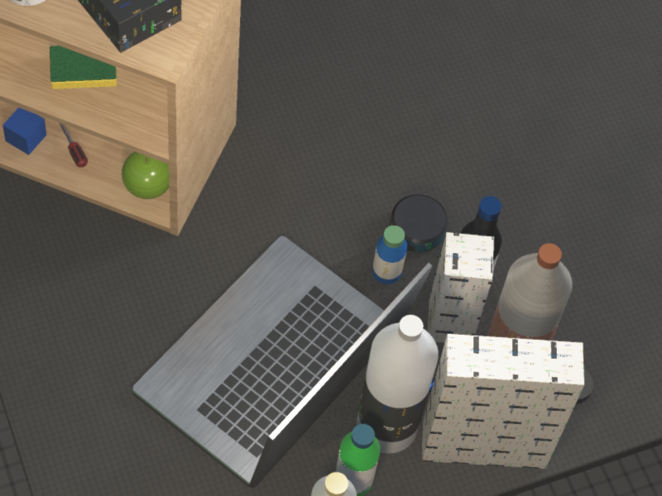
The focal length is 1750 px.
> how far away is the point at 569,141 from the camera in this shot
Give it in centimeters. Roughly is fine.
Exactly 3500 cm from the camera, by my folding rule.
It looks closer to 274 cm, so I'd double-check that 3500 cm.
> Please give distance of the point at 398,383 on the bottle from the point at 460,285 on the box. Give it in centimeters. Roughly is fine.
about 21 cm
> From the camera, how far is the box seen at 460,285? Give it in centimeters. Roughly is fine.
about 239 cm
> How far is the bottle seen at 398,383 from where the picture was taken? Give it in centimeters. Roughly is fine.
about 225 cm
